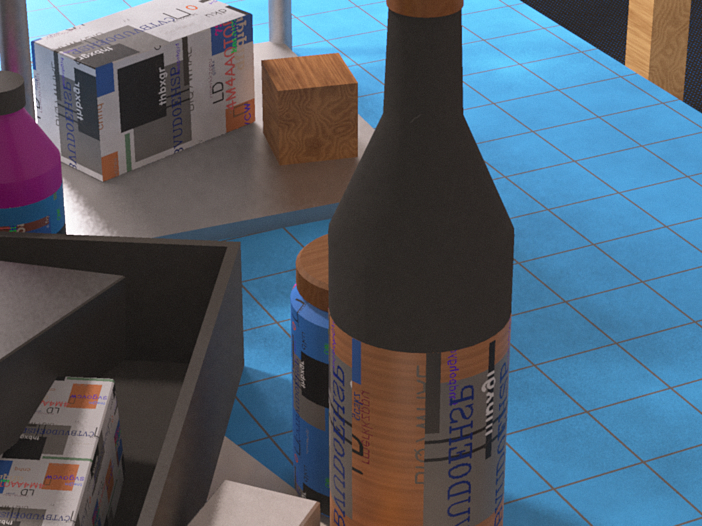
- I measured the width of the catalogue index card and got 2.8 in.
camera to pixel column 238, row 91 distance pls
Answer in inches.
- Pixel column 238, row 91 is at a depth of 52.3 in.
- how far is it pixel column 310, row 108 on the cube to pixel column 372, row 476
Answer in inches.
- Going straight from pixel column 310, row 108 on the cube to pixel column 372, row 476 covers 18.6 in.
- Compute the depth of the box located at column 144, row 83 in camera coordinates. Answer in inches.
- The box located at column 144, row 83 has a depth from the camera of 49.9 in.
